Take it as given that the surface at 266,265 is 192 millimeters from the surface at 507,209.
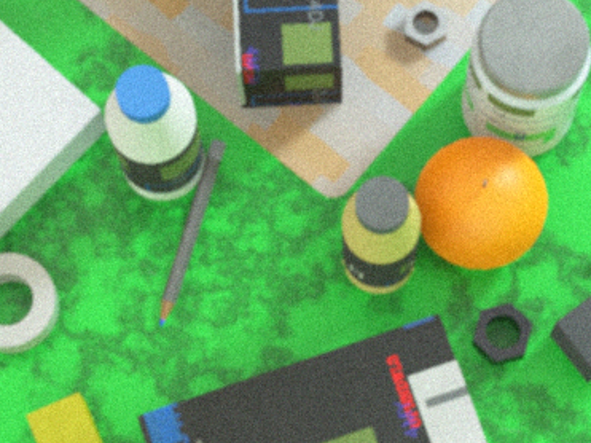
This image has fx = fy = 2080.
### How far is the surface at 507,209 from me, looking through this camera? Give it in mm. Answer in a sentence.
In camera coordinates, the surface at 507,209 has a depth of 1454 millimeters.

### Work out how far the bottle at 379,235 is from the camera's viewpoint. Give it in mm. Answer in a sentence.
The depth of the bottle at 379,235 is 1400 millimeters.

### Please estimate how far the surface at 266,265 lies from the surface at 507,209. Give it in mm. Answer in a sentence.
As the crow flies, the surface at 266,265 to the surface at 507,209 is 192 millimeters.

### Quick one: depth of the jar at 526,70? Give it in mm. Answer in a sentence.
The z-distance from the camera to the jar at 526,70 is 1411 millimeters.

